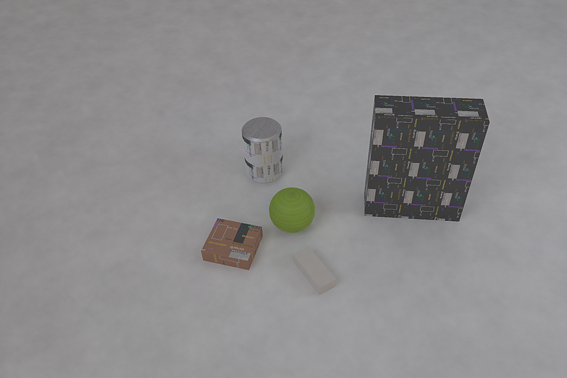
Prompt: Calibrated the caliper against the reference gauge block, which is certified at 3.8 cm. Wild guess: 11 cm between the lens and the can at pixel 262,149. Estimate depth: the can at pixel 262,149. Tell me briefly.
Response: It's roughly 93.9 cm from the lens.

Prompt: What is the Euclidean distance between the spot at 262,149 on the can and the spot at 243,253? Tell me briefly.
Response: I get 20.4 cm.

